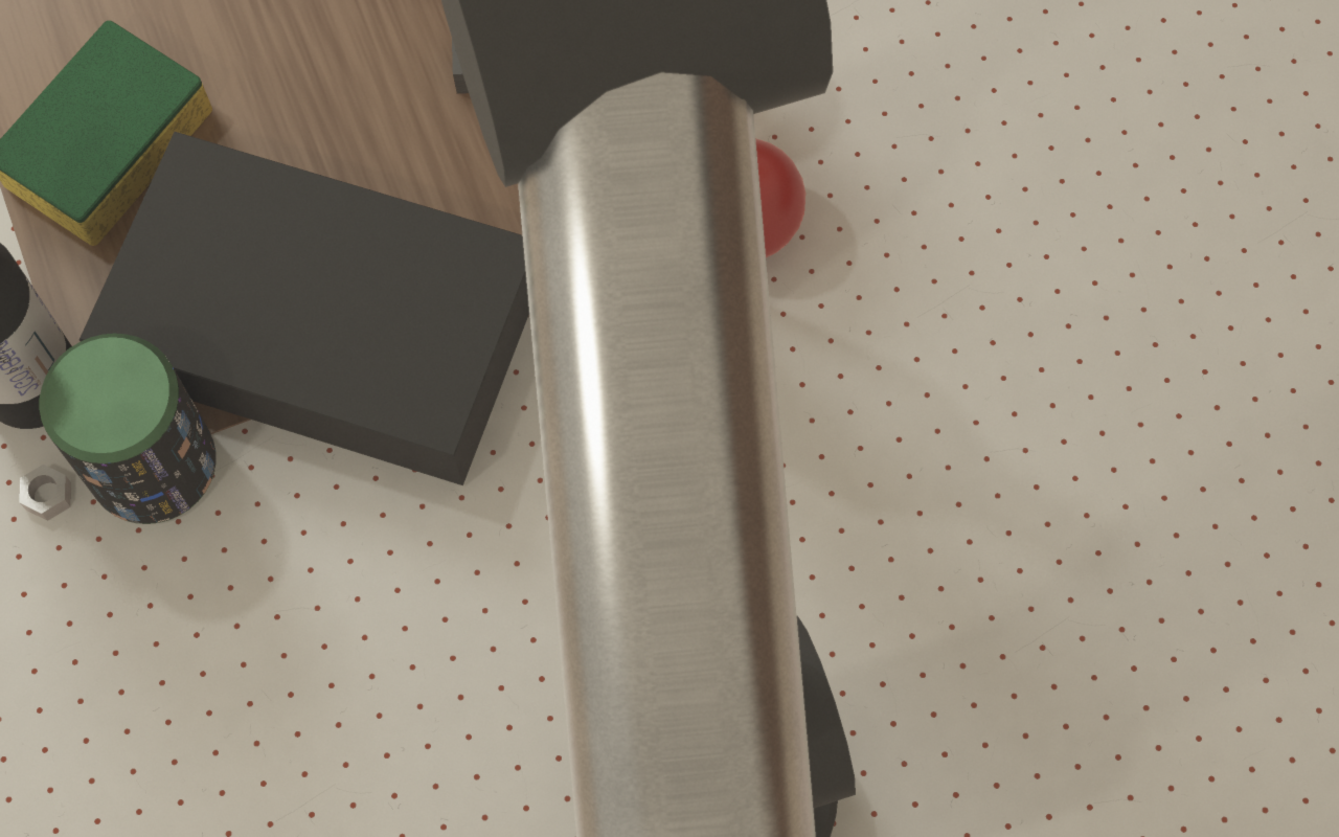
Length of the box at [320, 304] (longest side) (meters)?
0.23 m

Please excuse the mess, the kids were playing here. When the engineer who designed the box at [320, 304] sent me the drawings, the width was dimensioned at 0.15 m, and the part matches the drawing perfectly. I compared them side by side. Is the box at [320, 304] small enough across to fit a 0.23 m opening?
yes

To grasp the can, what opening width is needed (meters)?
0.07 m

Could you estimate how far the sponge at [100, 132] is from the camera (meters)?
1.42 m

